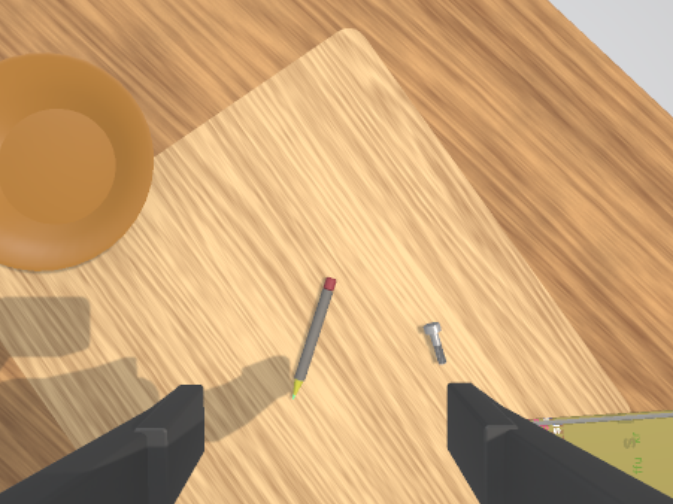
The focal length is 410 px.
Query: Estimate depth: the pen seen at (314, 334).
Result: I'd estimate 0.276 metres.
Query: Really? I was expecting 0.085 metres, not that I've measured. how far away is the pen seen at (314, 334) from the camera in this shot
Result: Its depth is about 0.276 metres.
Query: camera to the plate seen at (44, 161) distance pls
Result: Roughly 0.273 metres from the viewpoint.
